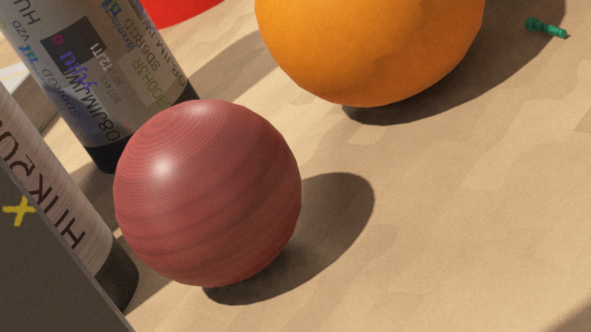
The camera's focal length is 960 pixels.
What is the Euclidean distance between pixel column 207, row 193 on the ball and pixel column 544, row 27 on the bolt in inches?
5.5
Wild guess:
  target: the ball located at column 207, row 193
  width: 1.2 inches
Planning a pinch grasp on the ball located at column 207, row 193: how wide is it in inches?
2.2
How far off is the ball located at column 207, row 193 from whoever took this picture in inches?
10.4
